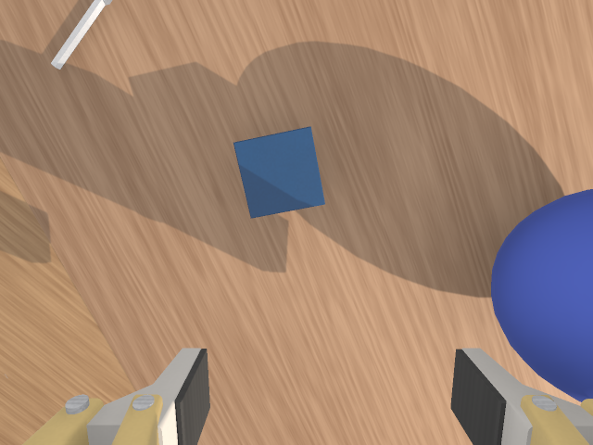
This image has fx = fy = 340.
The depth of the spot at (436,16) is 11.8 centimetres.
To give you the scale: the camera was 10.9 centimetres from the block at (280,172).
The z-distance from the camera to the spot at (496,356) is 14.8 centimetres.
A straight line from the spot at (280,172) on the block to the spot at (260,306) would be 6.5 centimetres long.
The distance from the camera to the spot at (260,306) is 14.7 centimetres.
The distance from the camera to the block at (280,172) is 10.9 centimetres.
